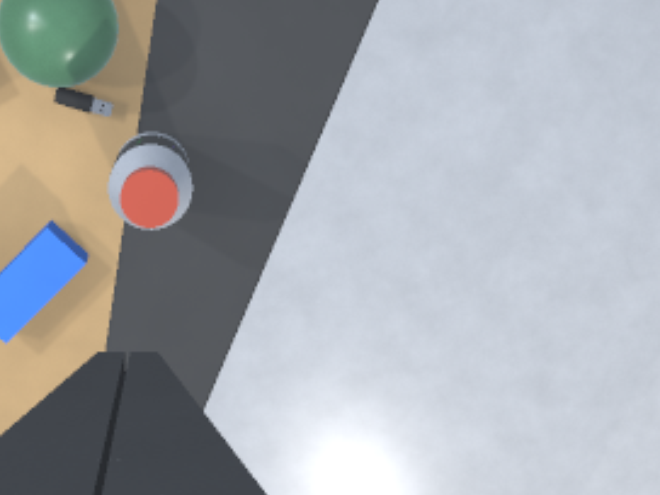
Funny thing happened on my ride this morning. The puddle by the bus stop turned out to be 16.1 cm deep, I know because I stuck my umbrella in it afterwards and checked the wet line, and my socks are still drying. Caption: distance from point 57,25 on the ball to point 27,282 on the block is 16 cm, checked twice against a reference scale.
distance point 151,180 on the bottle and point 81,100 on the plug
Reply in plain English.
It comes to 10 cm.
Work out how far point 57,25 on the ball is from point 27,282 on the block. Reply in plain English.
According to the information above, 16 cm.
